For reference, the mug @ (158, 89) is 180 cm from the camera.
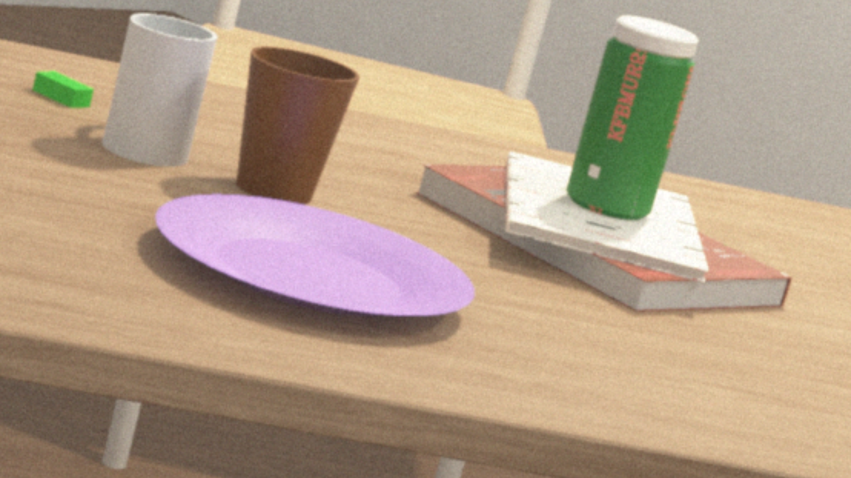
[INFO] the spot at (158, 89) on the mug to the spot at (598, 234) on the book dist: 34 cm.
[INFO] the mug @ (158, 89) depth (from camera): 180 cm.
